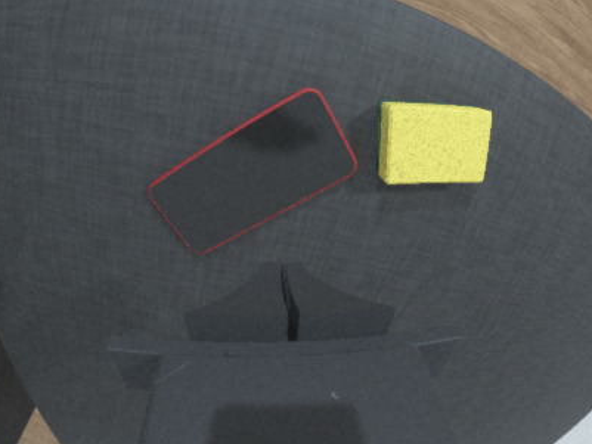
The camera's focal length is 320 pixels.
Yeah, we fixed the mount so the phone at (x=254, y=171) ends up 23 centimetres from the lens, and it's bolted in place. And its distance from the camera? 23 centimetres from the camera.
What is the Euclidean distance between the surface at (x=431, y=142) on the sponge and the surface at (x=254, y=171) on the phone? It comes to 12.9 centimetres.
